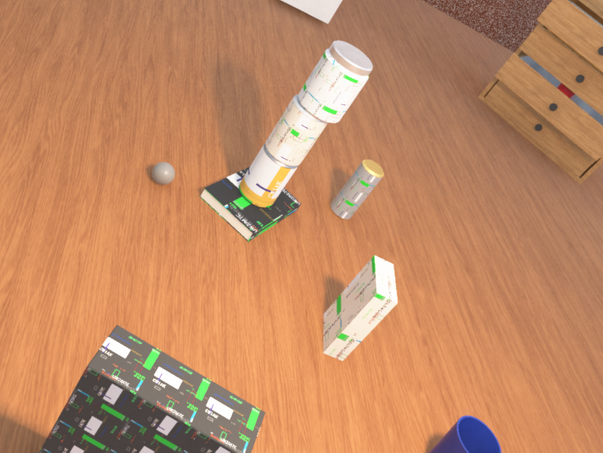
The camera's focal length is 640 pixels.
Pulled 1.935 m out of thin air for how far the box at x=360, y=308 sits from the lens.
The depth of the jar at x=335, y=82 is 1.021 m.
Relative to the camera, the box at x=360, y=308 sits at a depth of 0.987 m.
